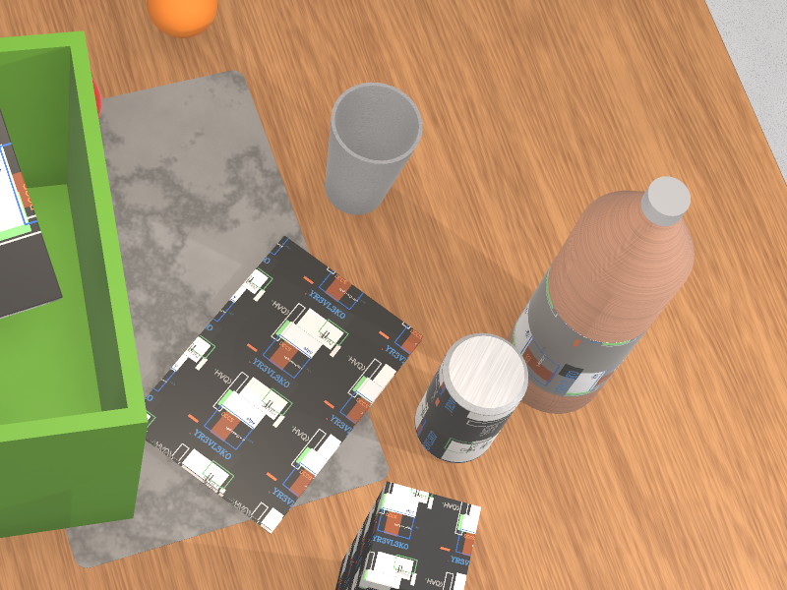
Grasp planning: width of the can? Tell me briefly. Approximately 0.06 m.
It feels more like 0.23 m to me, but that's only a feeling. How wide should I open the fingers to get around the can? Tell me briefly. It's about 0.06 m across.
